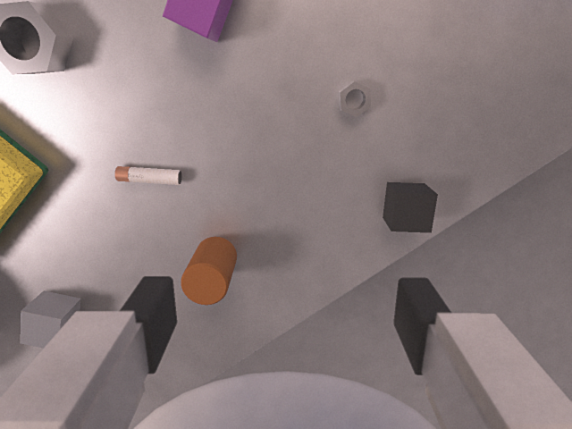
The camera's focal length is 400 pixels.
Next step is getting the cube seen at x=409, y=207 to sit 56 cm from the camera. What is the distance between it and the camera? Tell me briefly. Estimated at 26 cm.
